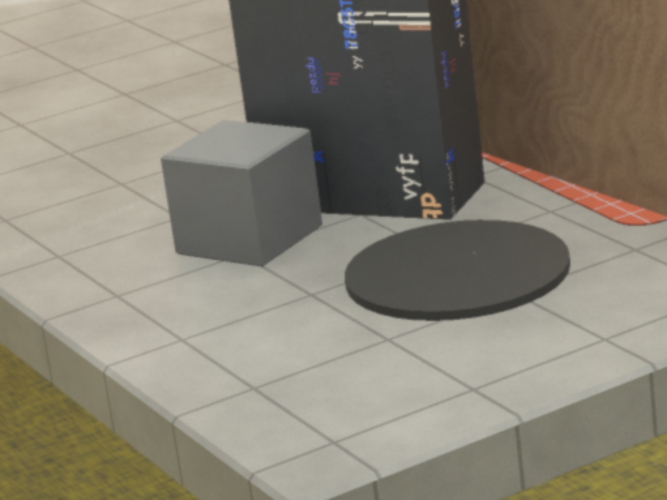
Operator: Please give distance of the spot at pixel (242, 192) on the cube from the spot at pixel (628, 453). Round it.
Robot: 1.23 metres
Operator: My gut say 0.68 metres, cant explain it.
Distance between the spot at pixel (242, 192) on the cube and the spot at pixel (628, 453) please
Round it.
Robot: 1.23 metres
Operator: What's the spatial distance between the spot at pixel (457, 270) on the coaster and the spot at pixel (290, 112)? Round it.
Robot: 0.12 metres
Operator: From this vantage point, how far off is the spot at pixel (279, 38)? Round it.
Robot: 0.98 metres
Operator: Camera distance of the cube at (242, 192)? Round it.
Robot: 0.95 metres
